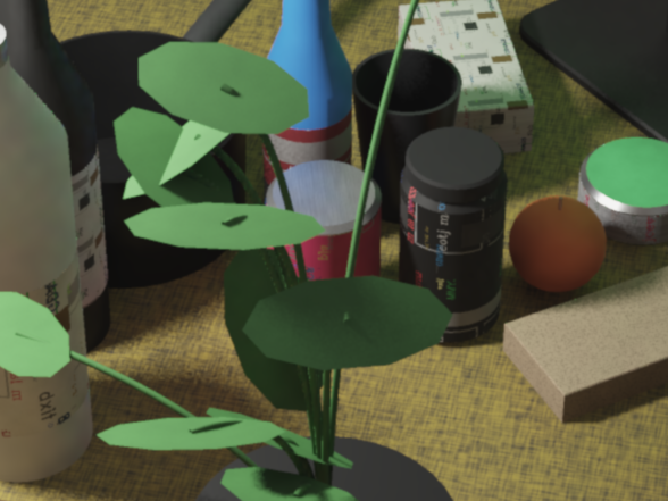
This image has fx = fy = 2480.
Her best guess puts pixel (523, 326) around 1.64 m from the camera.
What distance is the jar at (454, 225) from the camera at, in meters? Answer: about 1.57 m
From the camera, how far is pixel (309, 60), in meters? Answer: about 1.61 m
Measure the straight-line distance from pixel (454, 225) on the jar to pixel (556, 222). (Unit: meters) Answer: about 0.1 m
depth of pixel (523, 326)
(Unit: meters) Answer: about 1.62 m
